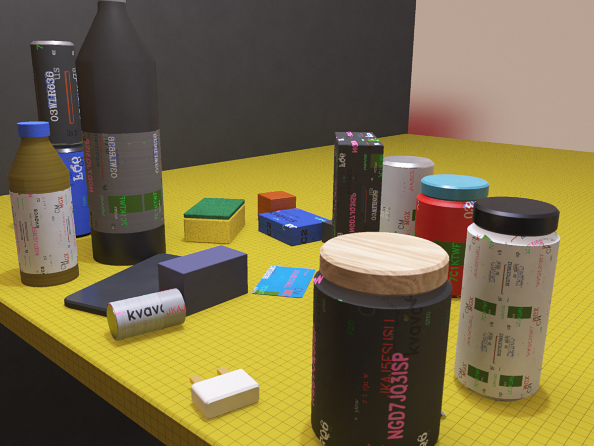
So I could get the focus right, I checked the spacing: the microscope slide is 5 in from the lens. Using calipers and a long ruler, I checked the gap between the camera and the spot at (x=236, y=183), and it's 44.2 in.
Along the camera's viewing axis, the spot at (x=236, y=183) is 44.2 in out.
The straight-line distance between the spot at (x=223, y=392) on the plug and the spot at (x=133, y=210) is 12.8 in.
